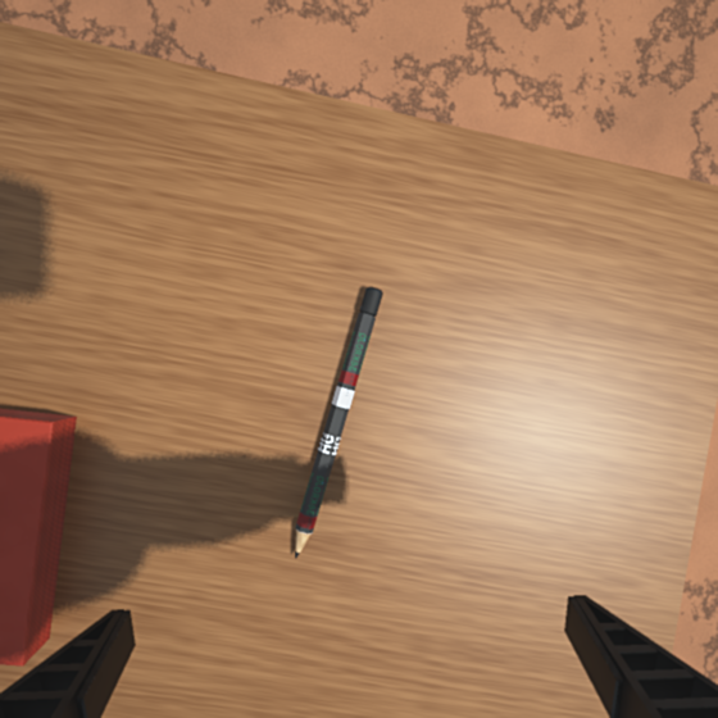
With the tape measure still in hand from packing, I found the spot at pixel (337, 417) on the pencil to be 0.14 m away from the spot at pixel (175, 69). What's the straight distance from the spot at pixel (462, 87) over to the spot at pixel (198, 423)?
0.161 m

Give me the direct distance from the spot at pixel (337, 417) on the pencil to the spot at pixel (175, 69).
0.14 m

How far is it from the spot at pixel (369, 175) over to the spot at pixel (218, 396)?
0.1 m

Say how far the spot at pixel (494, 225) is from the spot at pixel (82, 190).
0.152 m

